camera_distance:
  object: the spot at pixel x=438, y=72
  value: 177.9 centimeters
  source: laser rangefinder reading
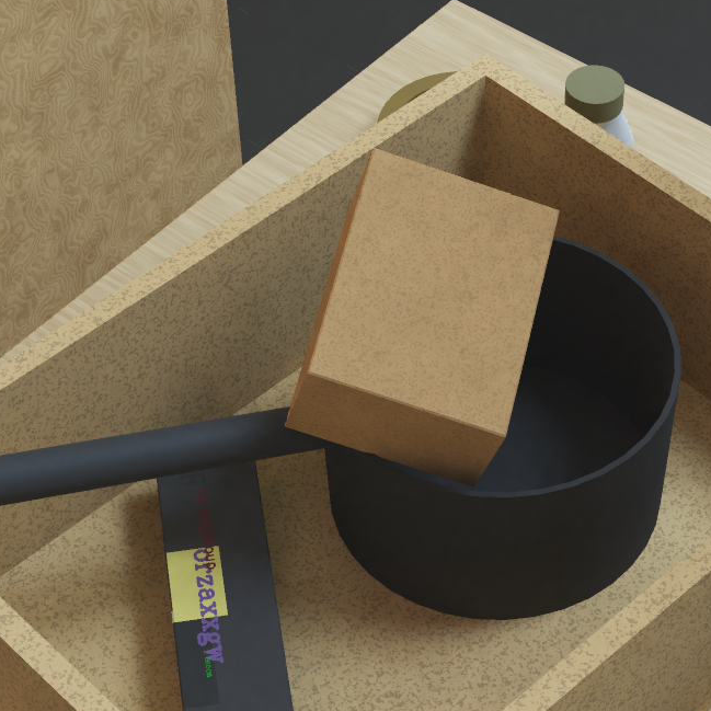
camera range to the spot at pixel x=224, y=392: 150.8 centimeters.
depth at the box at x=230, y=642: 133.9 centimeters.
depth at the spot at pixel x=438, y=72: 177.9 centimeters.
